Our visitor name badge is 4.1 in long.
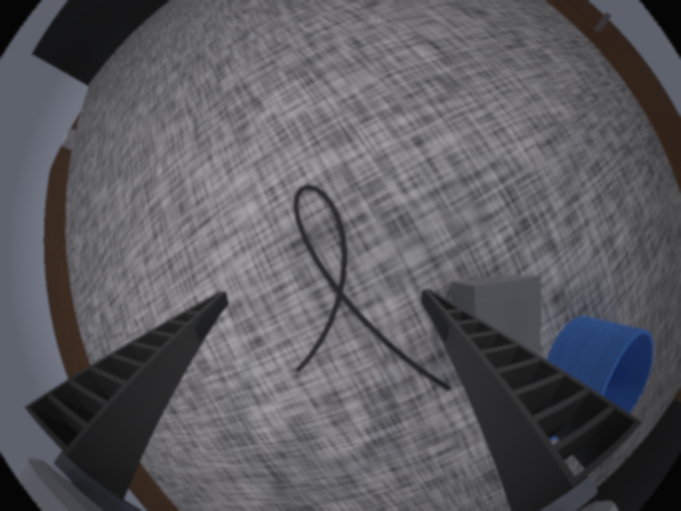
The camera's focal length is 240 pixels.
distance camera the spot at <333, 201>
7.2 in.

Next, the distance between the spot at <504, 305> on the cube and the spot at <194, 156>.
11.7 in.

